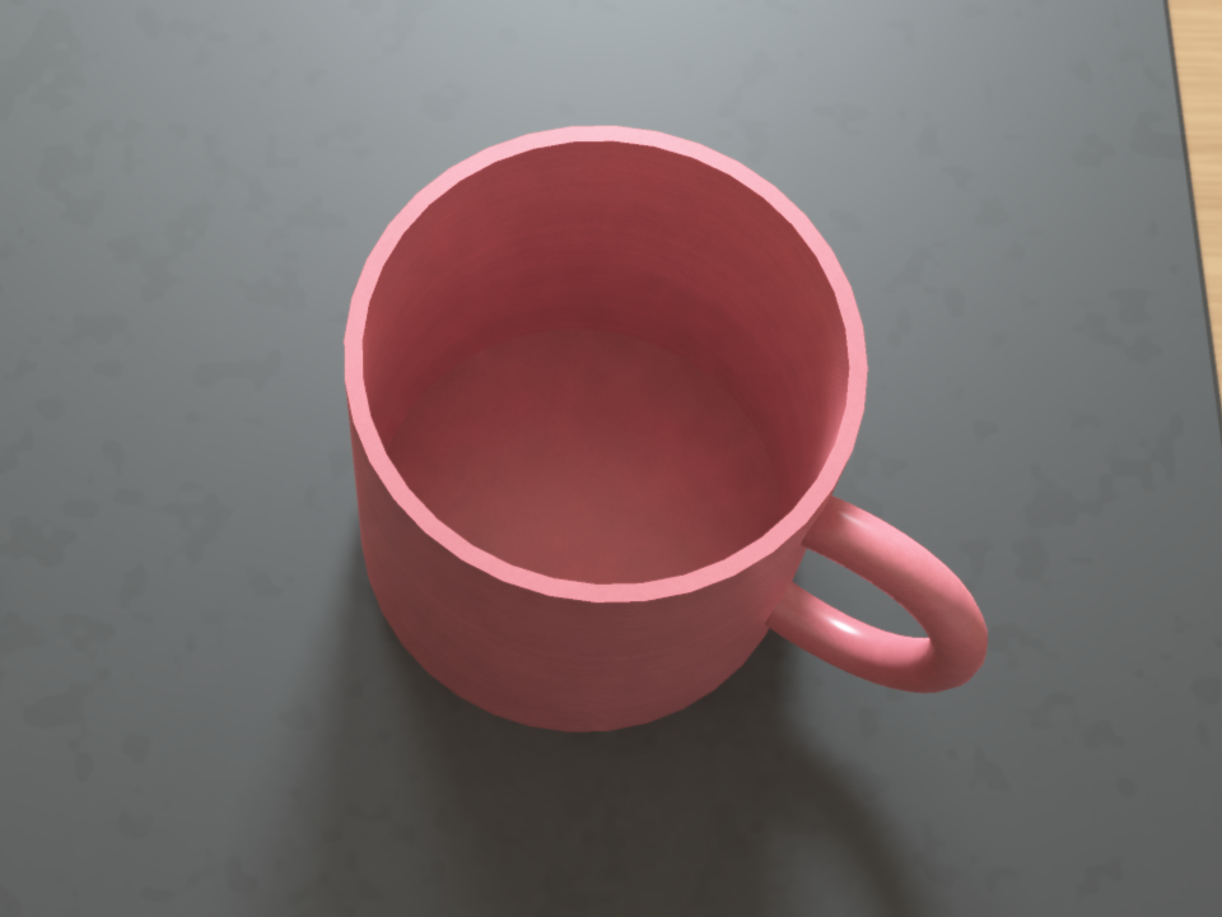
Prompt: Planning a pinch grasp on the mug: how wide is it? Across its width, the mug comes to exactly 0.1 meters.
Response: 0.1 meters

